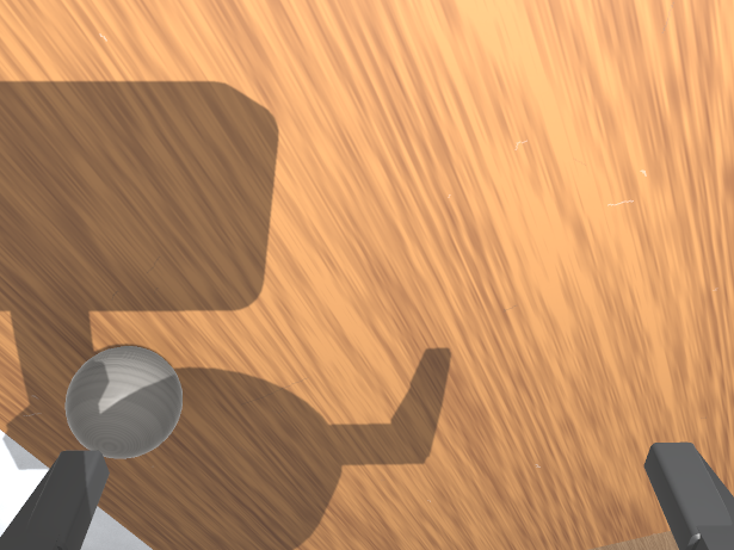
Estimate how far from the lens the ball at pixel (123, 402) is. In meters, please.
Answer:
0.233
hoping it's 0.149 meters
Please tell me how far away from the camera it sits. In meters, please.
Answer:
0.233
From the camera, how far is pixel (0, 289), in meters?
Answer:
0.245
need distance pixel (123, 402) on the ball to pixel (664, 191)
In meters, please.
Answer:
0.202
